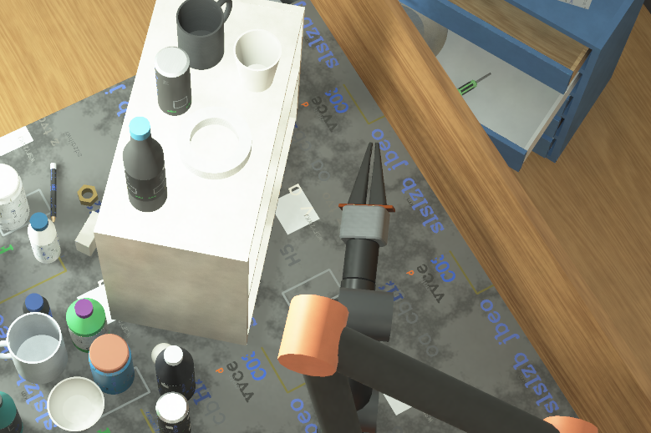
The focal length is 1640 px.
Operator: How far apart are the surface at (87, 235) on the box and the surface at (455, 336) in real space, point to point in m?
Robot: 0.66 metres
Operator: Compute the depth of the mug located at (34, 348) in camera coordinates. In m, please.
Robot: The depth is 2.8 metres.
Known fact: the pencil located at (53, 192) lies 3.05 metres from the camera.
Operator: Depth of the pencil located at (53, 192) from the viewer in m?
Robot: The depth is 3.05 metres.
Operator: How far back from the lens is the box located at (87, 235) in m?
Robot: The camera is 2.98 metres from the box located at (87, 235).
